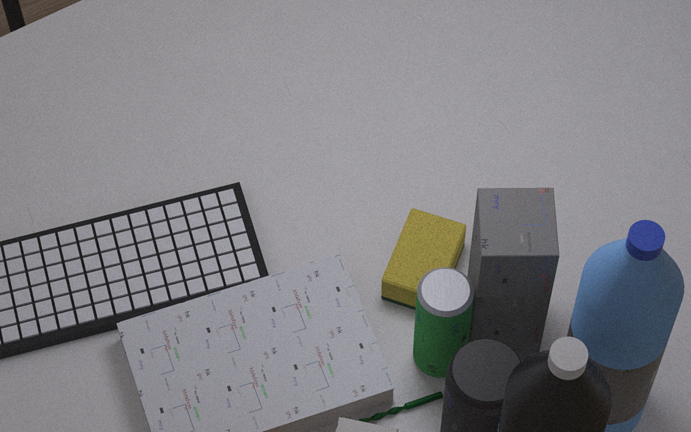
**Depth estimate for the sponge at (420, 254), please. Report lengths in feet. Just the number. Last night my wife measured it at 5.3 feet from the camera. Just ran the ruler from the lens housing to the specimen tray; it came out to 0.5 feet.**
5.3

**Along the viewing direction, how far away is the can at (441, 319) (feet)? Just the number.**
4.9

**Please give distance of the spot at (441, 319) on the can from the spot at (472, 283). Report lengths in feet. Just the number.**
0.2

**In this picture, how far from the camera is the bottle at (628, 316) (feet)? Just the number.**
4.4

